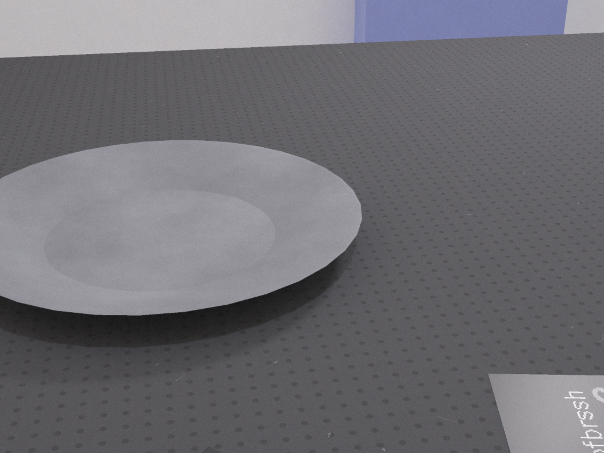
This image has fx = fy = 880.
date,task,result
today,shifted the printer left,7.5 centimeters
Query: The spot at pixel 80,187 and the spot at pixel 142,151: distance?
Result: roughly 5.2 centimeters
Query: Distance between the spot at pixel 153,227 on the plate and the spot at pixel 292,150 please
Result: roughly 14.9 centimeters
